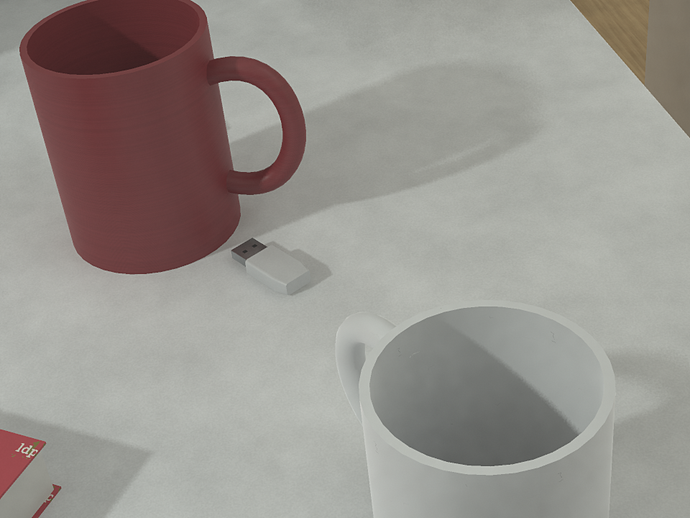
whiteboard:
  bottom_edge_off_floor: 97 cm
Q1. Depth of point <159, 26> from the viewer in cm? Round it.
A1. 53

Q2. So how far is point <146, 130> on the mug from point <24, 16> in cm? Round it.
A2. 30

